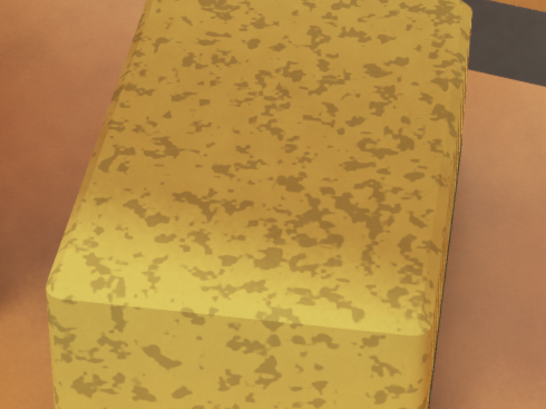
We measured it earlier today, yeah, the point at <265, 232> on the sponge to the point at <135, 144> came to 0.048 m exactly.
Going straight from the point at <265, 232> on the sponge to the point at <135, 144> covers 0.048 m.
